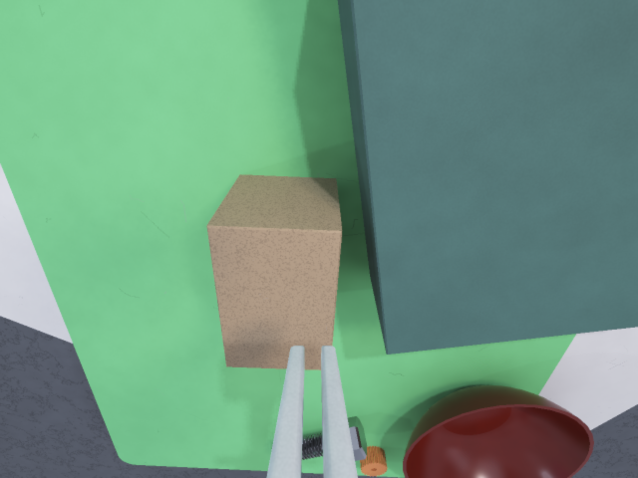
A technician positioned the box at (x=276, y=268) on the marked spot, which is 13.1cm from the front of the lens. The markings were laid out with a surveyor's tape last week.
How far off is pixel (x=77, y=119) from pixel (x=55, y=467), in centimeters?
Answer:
172.9cm
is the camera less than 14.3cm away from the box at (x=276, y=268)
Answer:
yes
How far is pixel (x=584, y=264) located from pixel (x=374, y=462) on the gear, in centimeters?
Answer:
24.4cm
